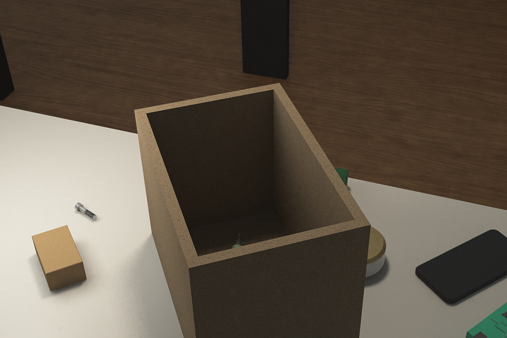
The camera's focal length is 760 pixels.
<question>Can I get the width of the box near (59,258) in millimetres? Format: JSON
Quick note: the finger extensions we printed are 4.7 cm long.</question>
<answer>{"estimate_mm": 53}</answer>
